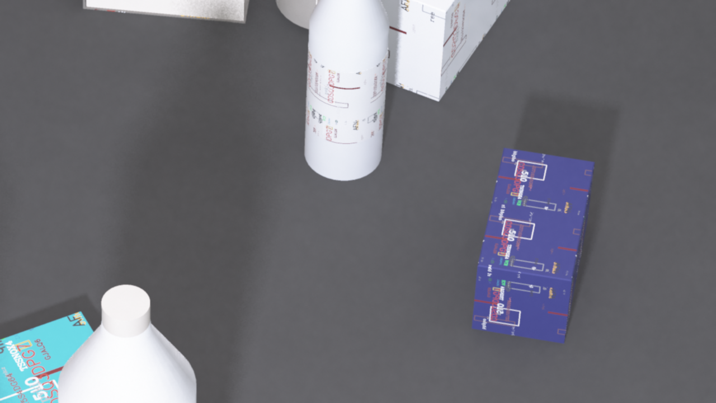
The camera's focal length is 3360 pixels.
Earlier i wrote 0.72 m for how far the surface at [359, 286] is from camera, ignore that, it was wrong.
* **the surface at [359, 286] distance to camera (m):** 2.52
